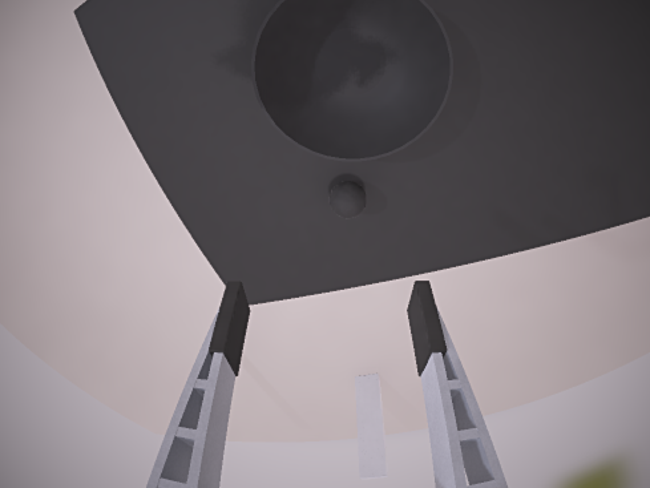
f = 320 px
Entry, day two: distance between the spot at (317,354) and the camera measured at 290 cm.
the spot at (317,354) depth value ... 290 cm
